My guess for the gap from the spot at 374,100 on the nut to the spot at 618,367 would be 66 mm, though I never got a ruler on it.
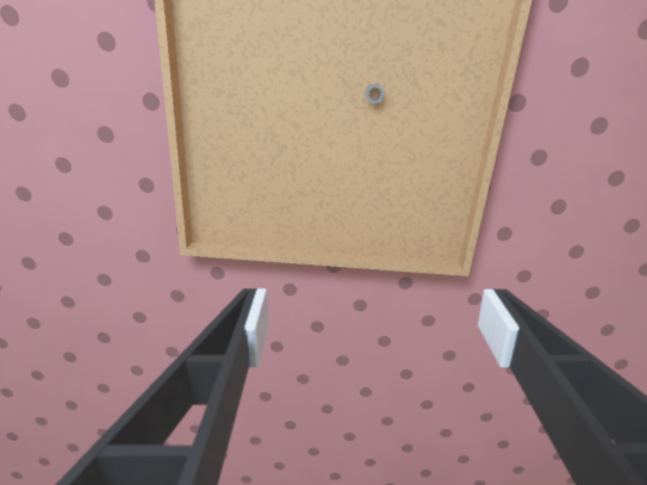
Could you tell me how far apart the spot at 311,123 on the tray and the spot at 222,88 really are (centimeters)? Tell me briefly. They're about 5.3 cm apart.
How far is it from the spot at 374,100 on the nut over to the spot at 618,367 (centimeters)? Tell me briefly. My estimate is 27.1 cm.
